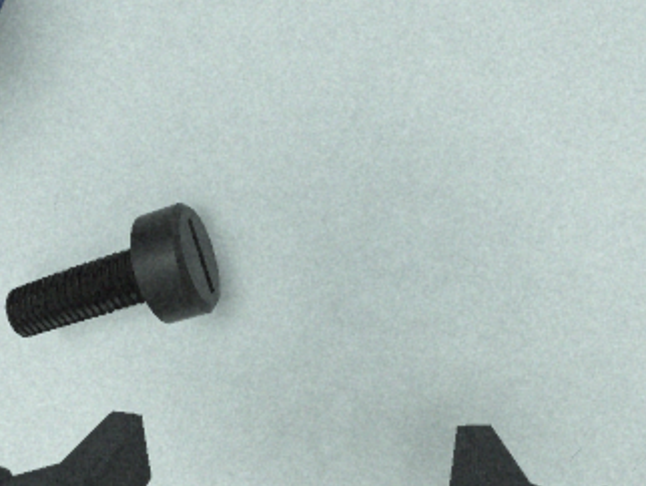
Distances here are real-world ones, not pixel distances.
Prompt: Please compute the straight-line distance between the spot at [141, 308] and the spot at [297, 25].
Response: Close to 12 cm.

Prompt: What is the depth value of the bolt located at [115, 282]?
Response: Roughly 16.3 cm.

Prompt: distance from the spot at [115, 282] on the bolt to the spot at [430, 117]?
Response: My estimate is 12.2 cm.

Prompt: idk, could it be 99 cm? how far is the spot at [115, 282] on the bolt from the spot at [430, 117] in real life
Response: ~12.2 cm

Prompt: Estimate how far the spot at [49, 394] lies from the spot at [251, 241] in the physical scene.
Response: Close to 11.7 cm.

